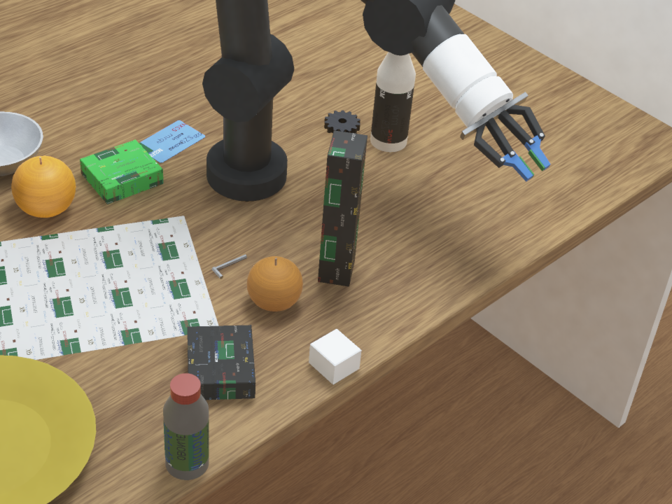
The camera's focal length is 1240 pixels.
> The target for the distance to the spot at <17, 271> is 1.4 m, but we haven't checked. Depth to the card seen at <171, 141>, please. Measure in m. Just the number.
1.72
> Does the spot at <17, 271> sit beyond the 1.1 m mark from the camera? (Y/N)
Y.
